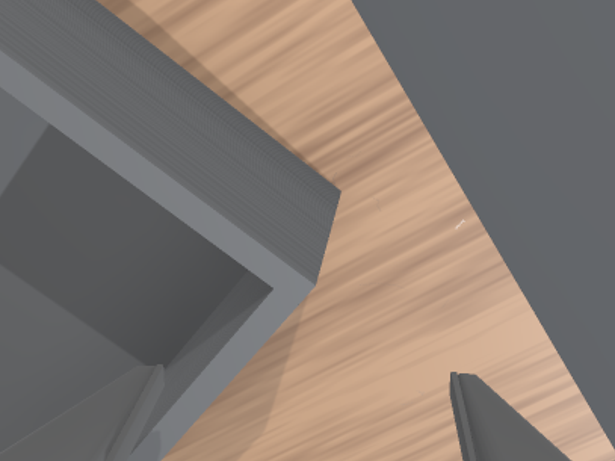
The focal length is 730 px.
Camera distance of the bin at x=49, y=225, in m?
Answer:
About 0.248 m from the camera.
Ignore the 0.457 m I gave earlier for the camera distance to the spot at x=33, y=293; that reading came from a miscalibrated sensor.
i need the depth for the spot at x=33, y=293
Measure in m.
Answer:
Roughly 0.258 m.
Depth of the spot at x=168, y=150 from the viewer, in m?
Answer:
It's about 0.175 m away.
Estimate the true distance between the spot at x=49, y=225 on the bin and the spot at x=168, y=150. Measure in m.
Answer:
Roughly 0.09 m in a straight line.
